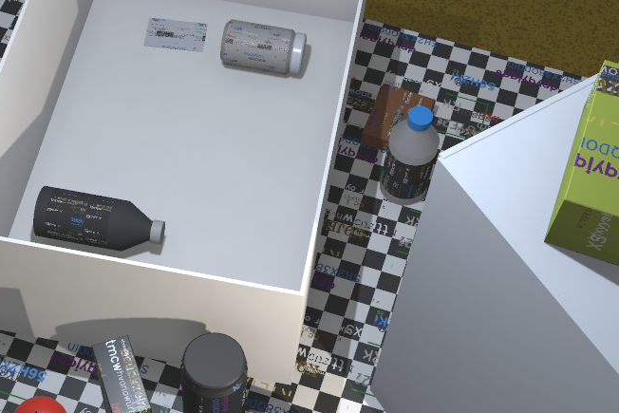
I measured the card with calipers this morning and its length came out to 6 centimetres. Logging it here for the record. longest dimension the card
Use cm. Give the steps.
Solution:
Physical size = 6.0 cm, as given
So the length is 6.0 cm.
